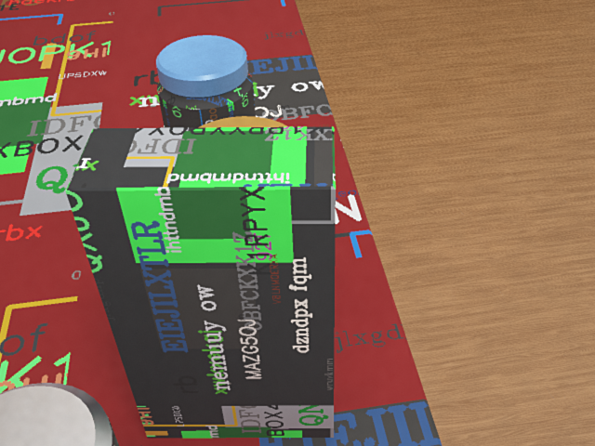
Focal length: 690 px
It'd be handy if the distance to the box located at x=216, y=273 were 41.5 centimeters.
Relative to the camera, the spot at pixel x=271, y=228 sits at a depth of 25.4 centimeters.
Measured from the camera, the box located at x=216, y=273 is 27.1 centimeters away.
